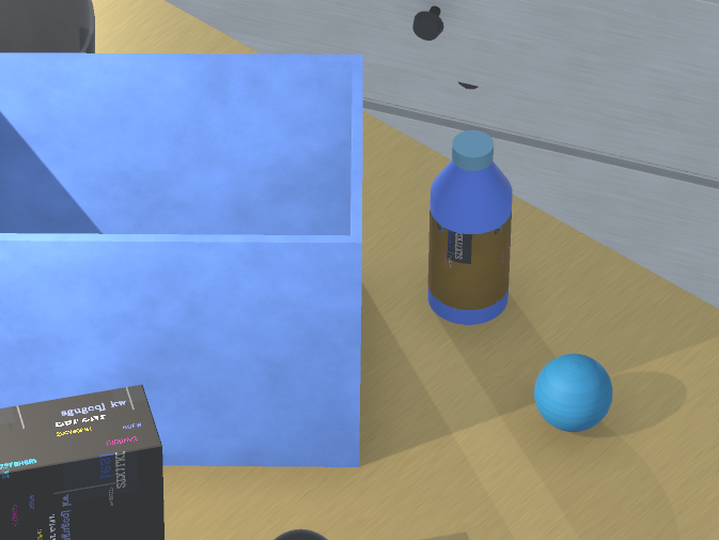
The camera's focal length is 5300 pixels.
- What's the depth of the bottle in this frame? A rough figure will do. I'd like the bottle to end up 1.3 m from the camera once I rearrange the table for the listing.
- 3.9 m
